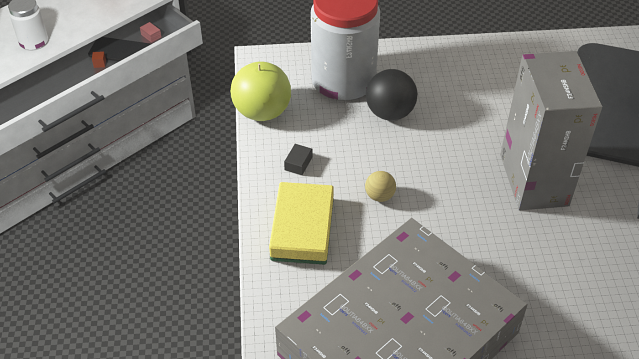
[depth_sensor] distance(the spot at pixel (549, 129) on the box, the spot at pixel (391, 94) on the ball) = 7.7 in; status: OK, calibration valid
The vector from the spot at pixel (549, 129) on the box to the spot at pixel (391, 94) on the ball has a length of 7.7 in.
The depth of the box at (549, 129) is 32.1 in.
